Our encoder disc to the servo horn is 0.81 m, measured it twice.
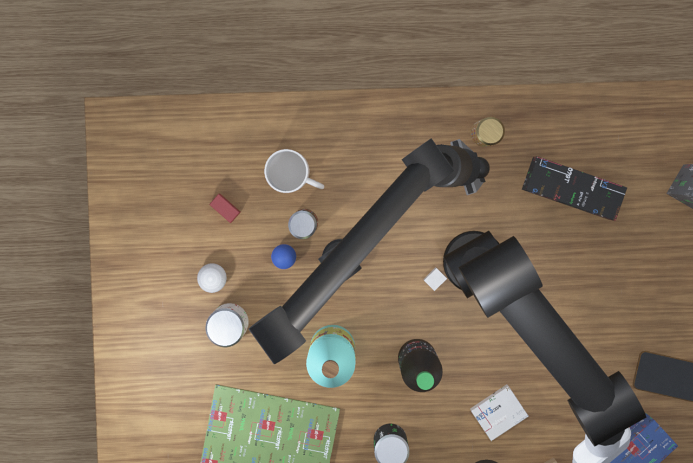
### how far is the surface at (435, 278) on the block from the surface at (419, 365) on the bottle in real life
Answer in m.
0.25

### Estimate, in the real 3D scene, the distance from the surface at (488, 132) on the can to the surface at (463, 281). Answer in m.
0.28

